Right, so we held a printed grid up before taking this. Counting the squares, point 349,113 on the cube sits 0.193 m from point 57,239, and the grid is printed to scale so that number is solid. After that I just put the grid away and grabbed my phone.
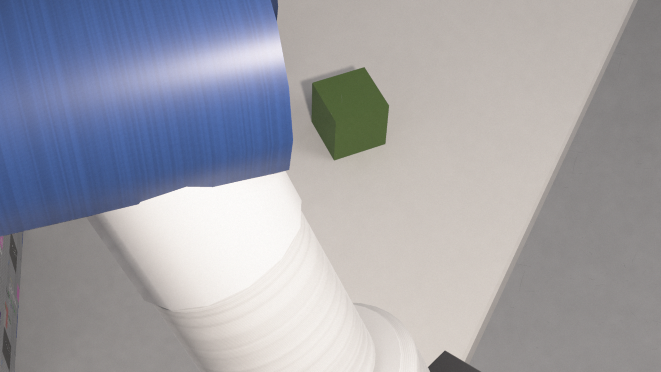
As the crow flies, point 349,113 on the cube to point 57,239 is 0.193 m.
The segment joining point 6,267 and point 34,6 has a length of 0.364 m.
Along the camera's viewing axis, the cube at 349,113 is 0.738 m out.
